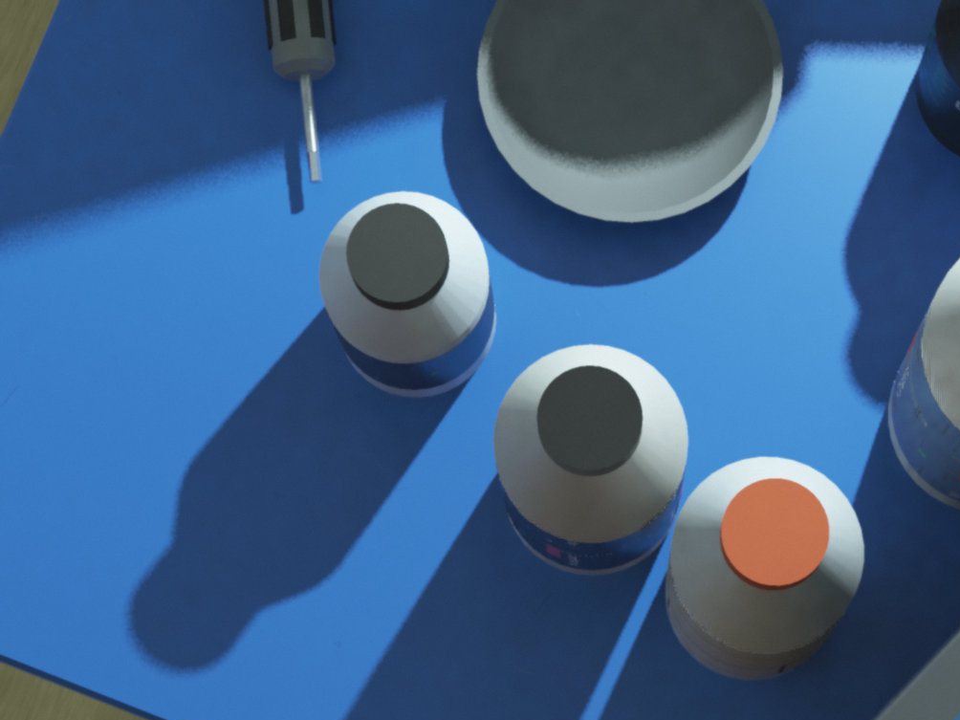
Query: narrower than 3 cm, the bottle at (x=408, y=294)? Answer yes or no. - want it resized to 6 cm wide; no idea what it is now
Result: No.
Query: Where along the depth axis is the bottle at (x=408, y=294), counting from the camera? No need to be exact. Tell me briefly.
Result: 101 cm.
